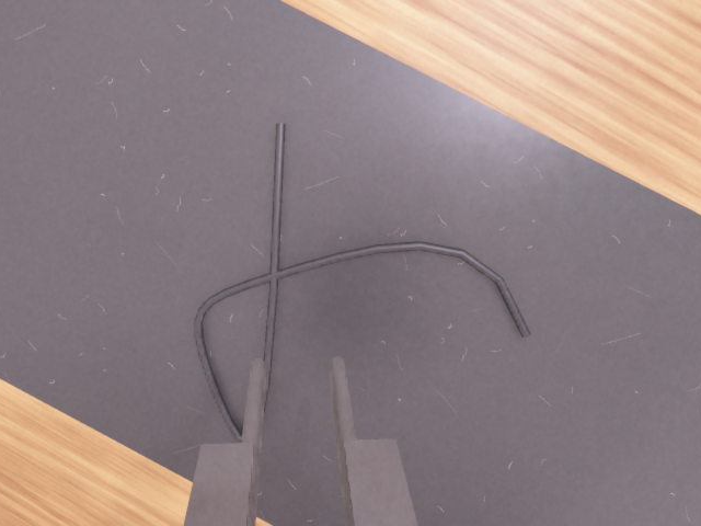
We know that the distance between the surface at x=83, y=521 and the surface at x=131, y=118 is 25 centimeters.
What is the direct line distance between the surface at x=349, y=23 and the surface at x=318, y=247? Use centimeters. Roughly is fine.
11
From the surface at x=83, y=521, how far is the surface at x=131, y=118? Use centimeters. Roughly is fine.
25
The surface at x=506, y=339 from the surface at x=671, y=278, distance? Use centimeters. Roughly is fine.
9
